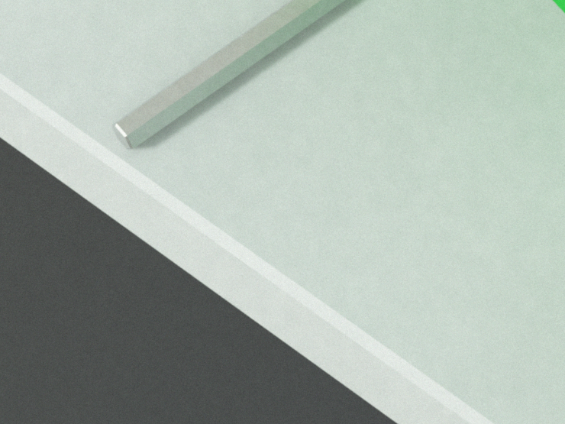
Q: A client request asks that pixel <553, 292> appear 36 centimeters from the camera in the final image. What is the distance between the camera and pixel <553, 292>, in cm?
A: 40.4 centimeters, roughly.
